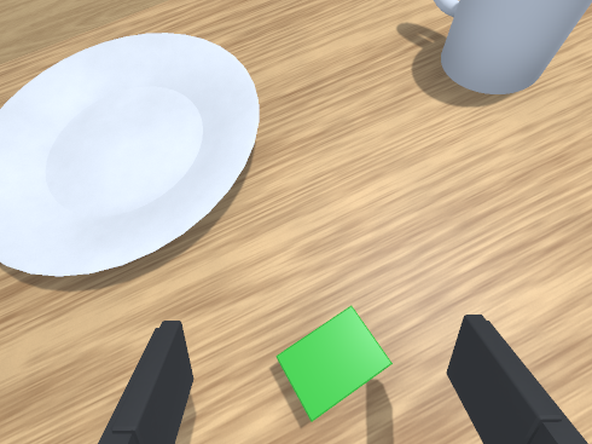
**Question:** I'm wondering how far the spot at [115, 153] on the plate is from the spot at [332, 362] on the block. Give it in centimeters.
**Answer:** 20.8cm

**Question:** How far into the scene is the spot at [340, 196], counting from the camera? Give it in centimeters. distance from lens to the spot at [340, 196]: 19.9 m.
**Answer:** It looks closer to 19.9cm, so I'd double-check that 19.9 m.

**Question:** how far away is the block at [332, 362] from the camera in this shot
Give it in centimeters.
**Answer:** 13.9cm

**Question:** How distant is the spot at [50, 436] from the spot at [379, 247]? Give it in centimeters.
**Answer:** 19.8cm

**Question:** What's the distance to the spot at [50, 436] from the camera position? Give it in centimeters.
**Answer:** 15.6cm

